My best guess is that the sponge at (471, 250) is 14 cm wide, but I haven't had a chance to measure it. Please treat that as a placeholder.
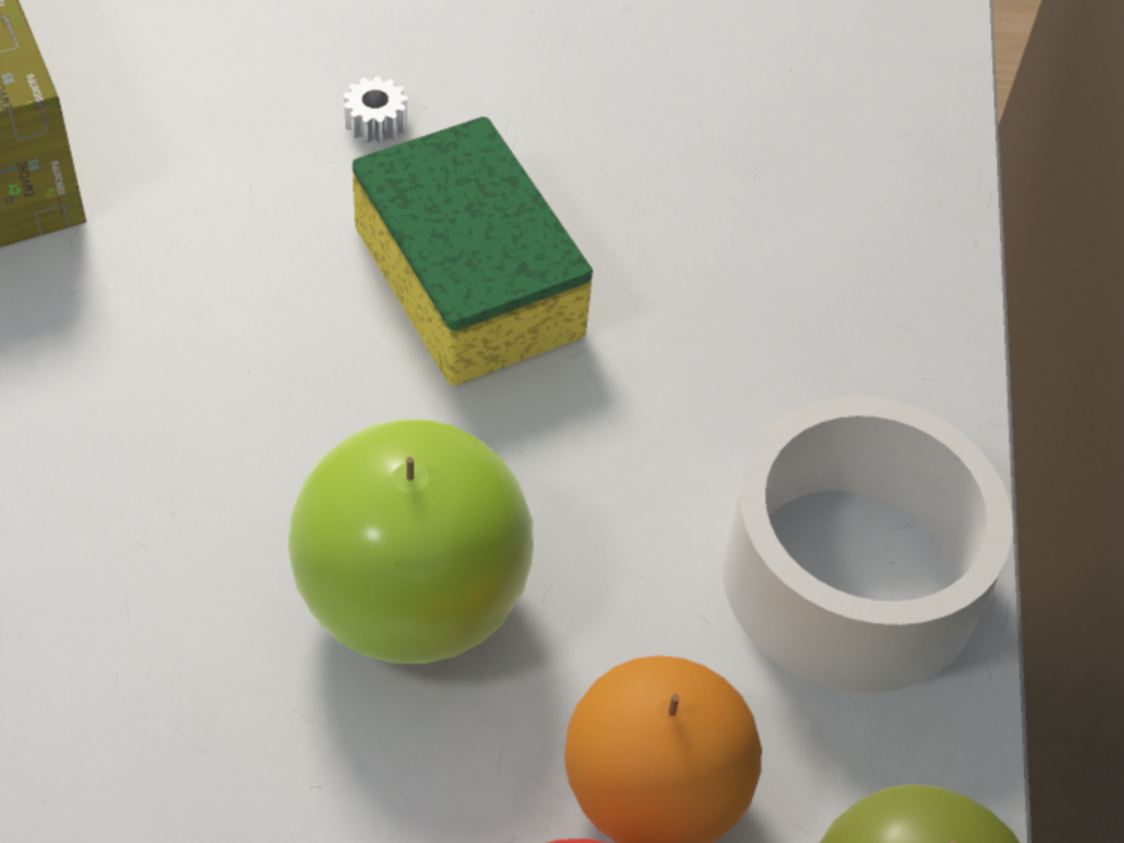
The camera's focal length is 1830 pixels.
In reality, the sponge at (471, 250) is 6.9 cm wide.
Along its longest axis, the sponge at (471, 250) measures 10.2 cm.
